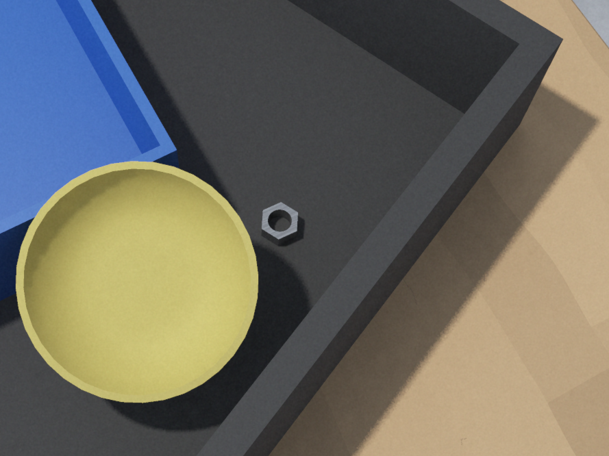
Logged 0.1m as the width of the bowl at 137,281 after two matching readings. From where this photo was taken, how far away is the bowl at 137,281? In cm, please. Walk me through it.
Physical size = 10.0 cm (given)
Endpoints: (16, 281), (257, 281)
Size in pixels = 257 − 16 = 241 px
Focal length ≈ 1050 px
Distance = focal length × physical size ÷ size in pixels = 1050 × 10.0 ÷ 241 = 43.6 cm
